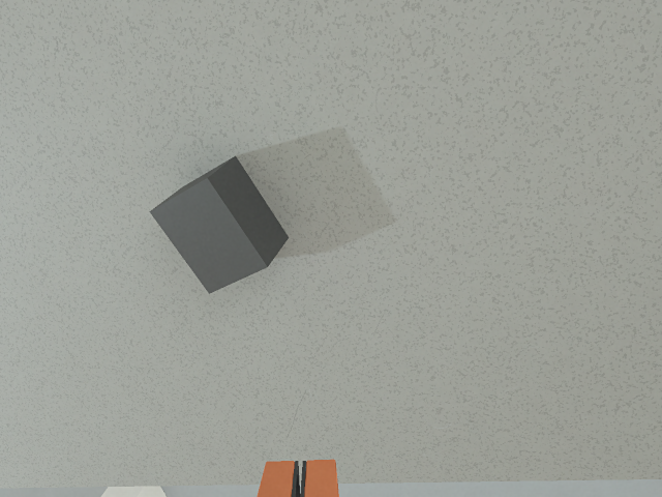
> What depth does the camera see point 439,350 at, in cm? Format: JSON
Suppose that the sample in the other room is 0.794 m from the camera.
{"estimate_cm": 27.6}
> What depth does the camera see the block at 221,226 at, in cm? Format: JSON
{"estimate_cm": 23.8}
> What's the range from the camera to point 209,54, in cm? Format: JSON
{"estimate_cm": 23.6}
